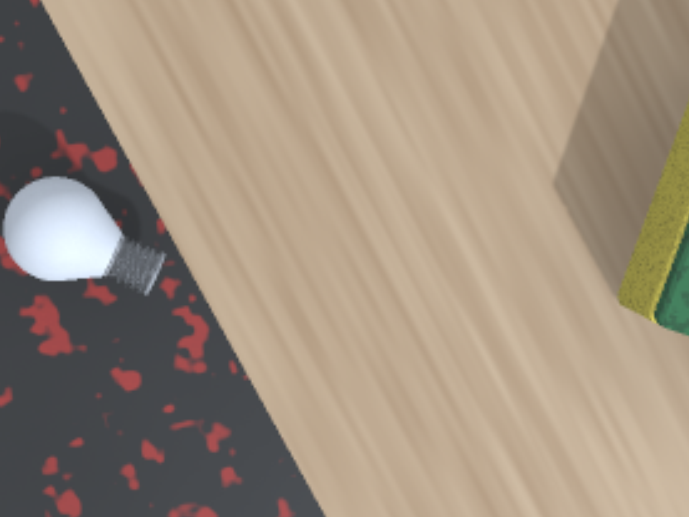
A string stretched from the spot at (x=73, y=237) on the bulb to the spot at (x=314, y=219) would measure 7 cm.
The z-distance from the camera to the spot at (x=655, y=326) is 39 cm.
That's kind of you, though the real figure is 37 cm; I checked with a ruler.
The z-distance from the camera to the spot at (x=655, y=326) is 37 cm.
